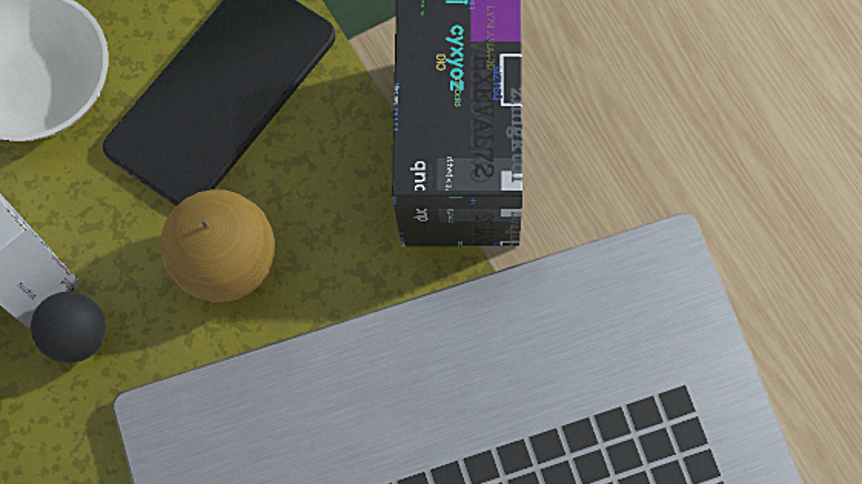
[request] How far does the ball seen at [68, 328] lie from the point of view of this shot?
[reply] 26.3 inches
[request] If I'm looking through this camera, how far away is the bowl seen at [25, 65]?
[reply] 29.3 inches
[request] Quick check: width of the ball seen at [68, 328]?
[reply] 1.5 inches
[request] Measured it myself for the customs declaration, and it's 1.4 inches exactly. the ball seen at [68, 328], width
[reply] 1.4 inches
